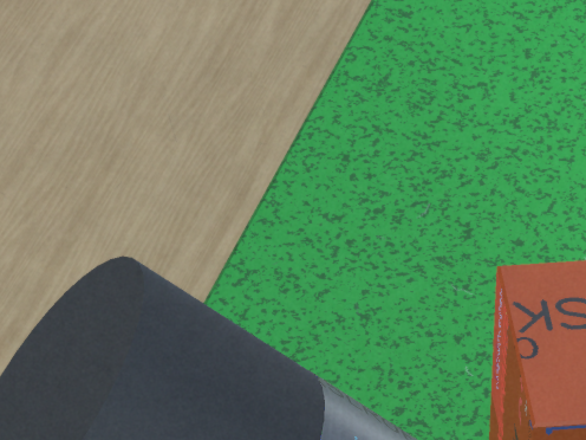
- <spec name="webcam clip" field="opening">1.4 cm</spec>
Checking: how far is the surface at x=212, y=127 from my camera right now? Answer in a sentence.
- That's 249.6 cm.
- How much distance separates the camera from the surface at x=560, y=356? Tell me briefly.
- Close to 96.6 cm.
